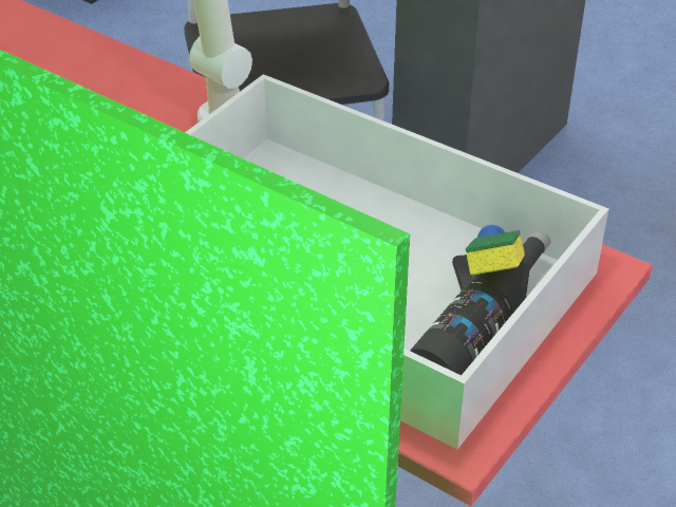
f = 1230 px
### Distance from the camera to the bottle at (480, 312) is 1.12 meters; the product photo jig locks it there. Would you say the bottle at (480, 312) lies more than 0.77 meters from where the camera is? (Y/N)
Y

